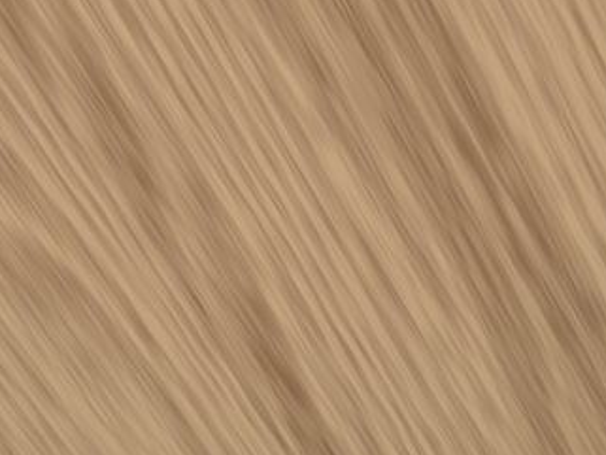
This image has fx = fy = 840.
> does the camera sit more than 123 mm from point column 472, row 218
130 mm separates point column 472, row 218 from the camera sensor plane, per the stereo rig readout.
yes
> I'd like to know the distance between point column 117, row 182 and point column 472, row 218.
approx. 54 mm
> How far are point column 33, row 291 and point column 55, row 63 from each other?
approx. 35 mm
